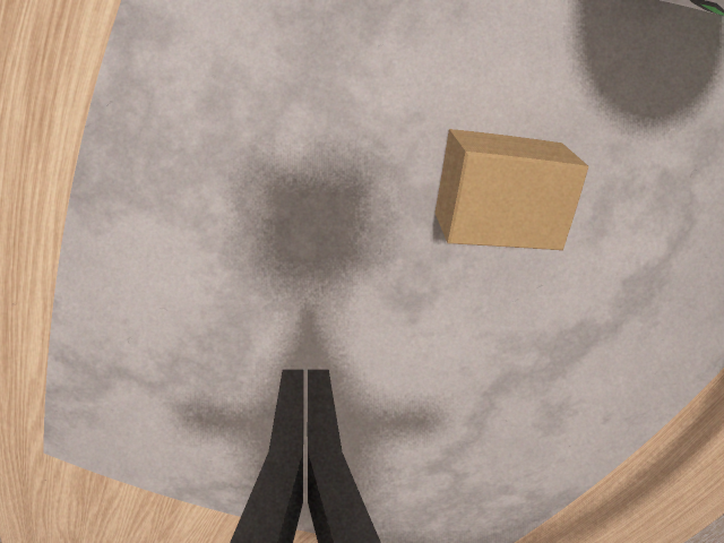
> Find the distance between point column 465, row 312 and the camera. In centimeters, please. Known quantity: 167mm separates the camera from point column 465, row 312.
16.7
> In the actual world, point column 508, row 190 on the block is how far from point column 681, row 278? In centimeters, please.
10.1
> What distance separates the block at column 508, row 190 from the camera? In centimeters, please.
12.1
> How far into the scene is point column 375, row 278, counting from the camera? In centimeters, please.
15.6
